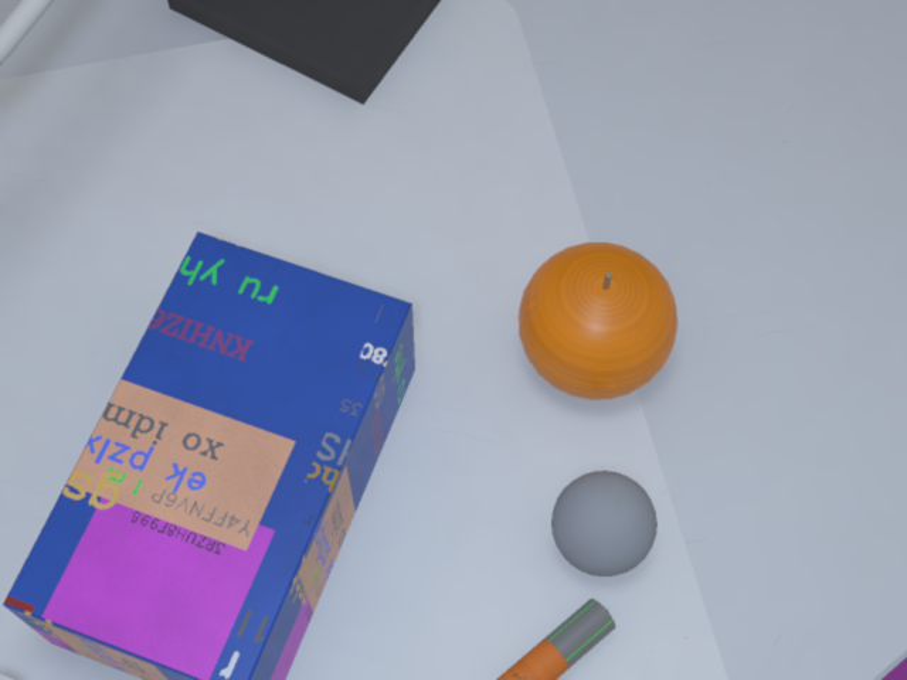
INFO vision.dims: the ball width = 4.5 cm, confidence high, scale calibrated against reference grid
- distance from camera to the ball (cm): 55.2
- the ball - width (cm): 4.5
